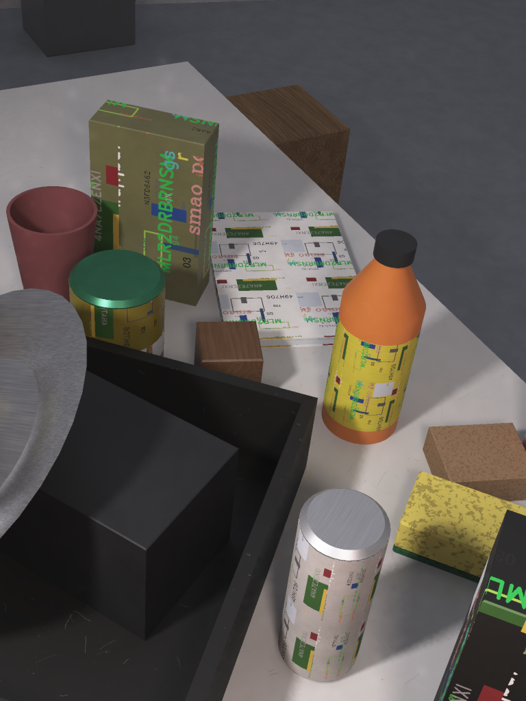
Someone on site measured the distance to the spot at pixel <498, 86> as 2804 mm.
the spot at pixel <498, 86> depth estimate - 2804 mm.
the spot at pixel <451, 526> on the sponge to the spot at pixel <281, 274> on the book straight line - 320 mm.
